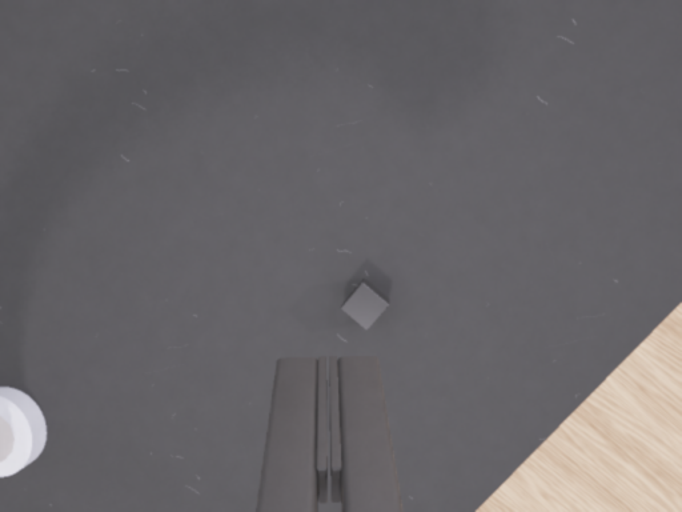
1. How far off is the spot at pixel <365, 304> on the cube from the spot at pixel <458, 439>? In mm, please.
162 millimetres
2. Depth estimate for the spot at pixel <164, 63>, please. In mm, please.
371 millimetres
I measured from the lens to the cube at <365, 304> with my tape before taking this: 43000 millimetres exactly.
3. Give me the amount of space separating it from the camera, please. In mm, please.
Roughly 337 millimetres. The 43000 millimetres figure must have the wrong number or unit.
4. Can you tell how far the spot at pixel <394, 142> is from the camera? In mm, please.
353 millimetres
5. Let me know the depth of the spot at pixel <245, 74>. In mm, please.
363 millimetres
